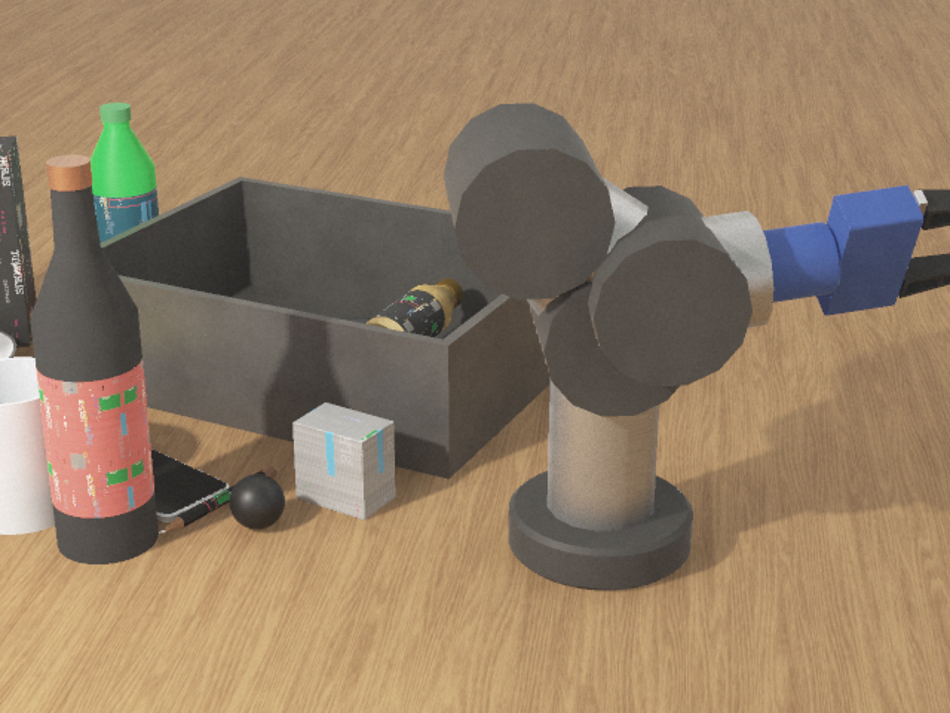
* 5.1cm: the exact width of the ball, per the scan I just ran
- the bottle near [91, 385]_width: 9.2cm.
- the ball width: 5.1cm.
